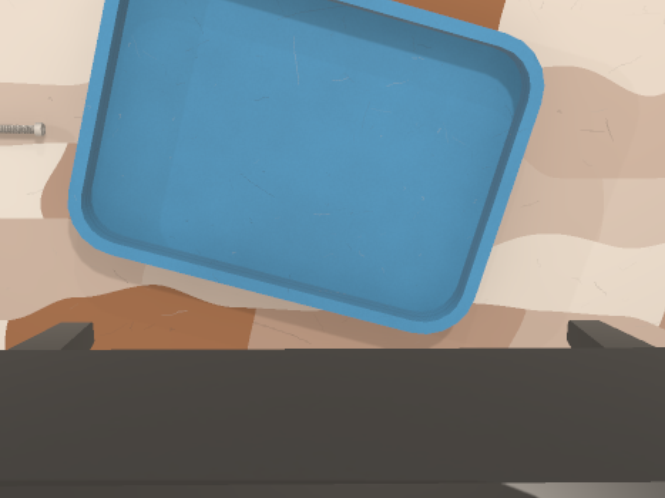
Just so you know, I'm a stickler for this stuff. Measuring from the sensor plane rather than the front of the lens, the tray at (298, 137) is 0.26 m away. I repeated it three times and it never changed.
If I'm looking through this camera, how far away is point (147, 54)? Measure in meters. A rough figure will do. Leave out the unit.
0.25

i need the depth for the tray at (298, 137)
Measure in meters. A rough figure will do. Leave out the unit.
0.26

